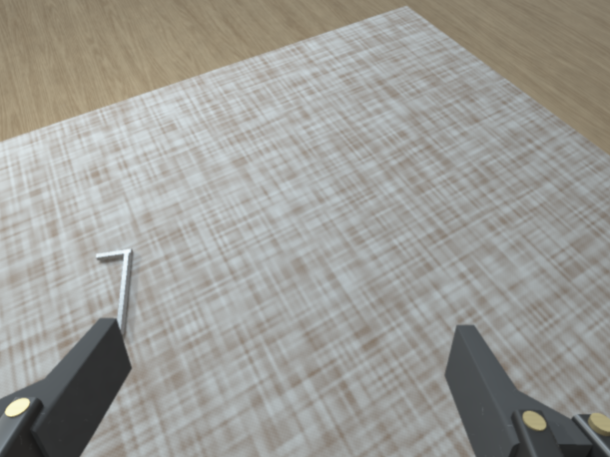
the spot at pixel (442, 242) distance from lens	25.9 cm
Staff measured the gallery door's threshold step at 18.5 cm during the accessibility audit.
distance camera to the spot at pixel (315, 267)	25 cm
